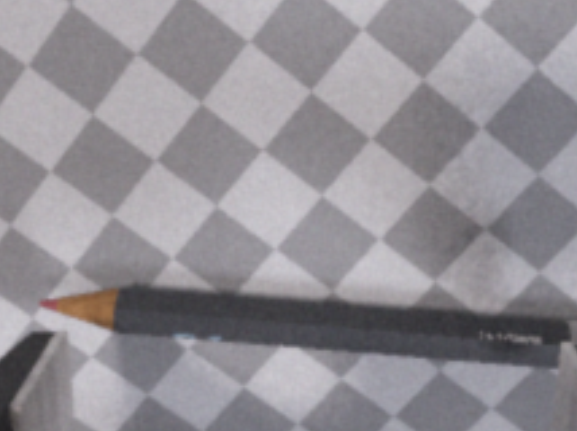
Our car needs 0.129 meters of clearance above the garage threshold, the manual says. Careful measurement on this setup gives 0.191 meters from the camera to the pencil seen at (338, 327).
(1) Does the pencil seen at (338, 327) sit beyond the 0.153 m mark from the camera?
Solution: yes
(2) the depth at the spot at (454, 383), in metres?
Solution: approx. 0.209 m
